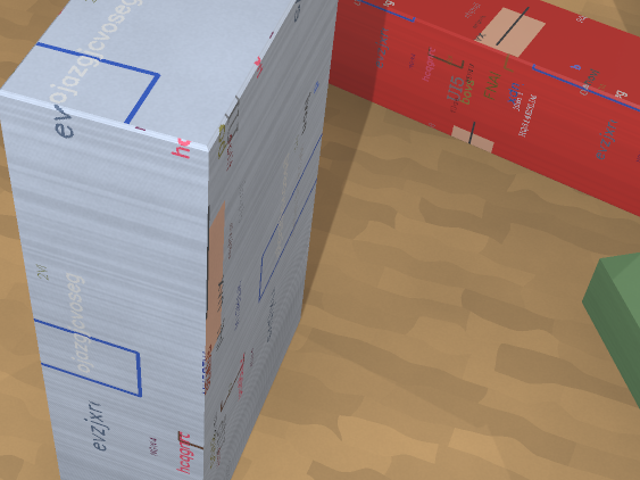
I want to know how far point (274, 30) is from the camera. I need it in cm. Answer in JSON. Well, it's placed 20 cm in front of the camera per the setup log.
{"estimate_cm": 20}
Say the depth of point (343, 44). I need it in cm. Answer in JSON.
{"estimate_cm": 38.2}
